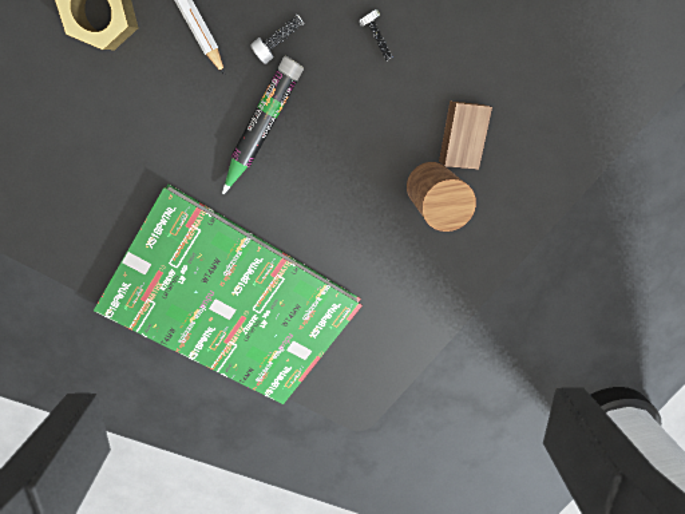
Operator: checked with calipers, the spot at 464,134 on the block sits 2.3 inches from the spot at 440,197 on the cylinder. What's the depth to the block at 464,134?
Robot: Depth: 13.4 inches.
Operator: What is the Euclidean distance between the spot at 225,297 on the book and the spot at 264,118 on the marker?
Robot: I get 5.8 inches.
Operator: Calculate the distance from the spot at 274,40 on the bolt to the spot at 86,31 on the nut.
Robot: I get 4.6 inches.
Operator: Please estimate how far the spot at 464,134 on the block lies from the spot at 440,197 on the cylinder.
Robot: 2.3 inches
